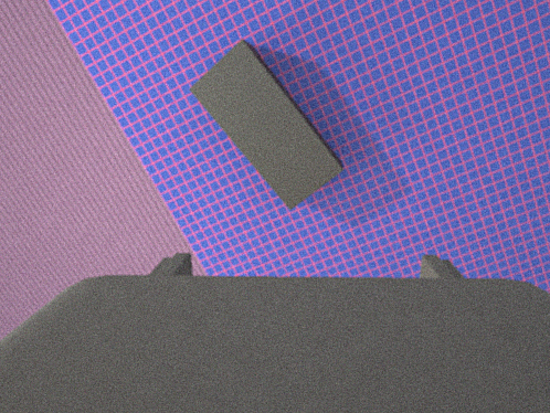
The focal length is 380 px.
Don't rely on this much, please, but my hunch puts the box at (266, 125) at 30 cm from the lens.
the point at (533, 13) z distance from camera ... 36.1 cm.
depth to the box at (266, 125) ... 37.9 cm.
